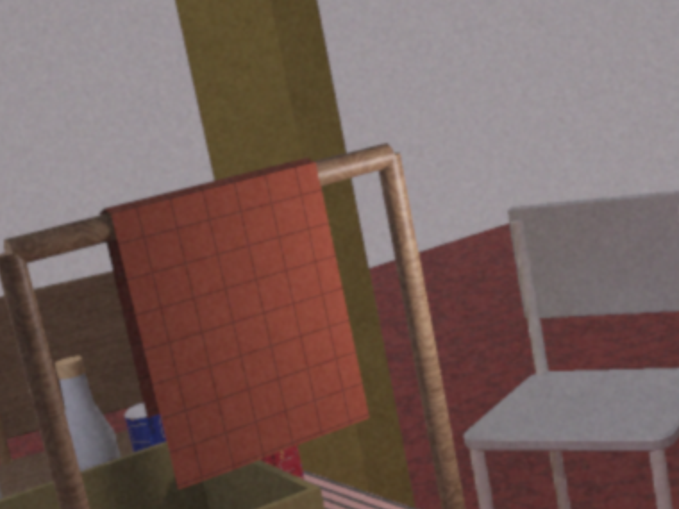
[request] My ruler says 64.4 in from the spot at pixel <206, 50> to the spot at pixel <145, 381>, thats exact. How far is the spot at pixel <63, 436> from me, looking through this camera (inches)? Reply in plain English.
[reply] The depth is 35.2 in.
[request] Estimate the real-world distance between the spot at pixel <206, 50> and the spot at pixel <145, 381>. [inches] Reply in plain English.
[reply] Straight line: 64.4 in.
